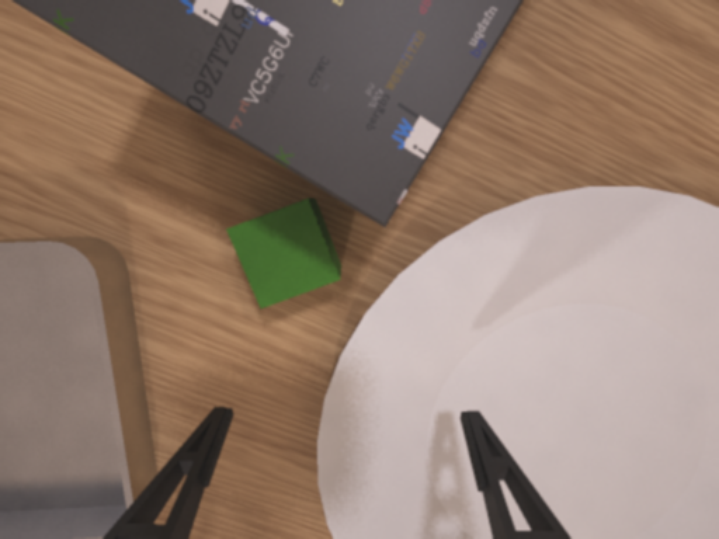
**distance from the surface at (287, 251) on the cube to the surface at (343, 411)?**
0.071 m

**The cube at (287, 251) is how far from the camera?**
0.126 m

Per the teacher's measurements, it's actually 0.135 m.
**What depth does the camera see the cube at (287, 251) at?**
0.135 m

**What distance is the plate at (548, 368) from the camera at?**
0.175 m

